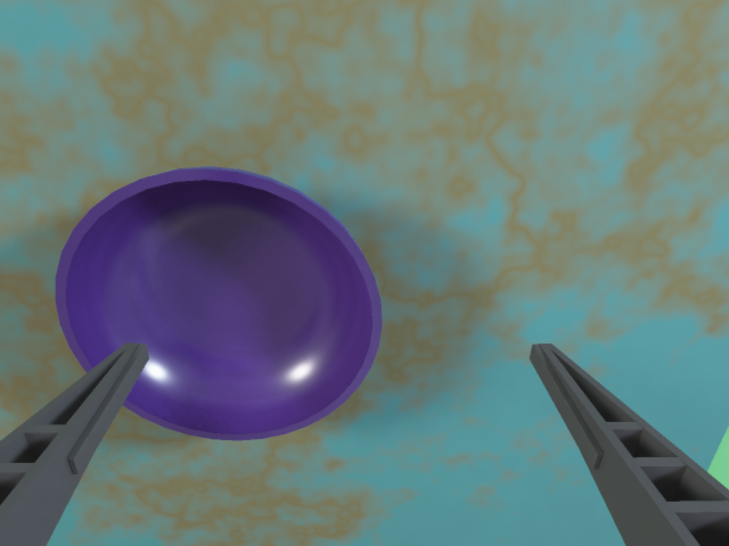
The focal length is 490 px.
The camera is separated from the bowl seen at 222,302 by 6.9in.
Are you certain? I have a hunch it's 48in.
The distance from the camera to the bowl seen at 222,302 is 6.9in.
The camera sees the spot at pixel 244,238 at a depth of 6.4in.
